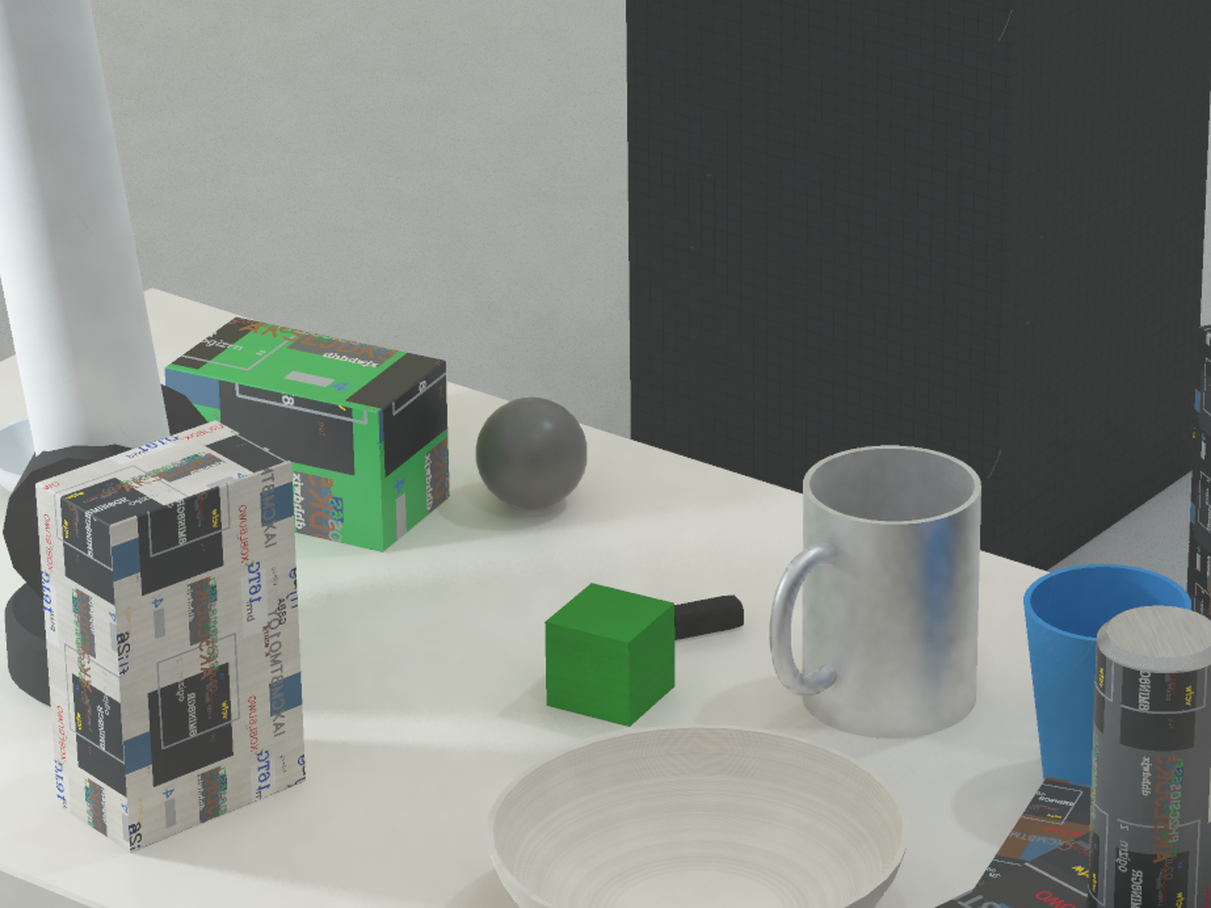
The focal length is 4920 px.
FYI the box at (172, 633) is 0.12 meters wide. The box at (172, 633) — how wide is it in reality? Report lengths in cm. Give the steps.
True size: about 12.0 cm (your figure)
So the width is 12.0 cm.
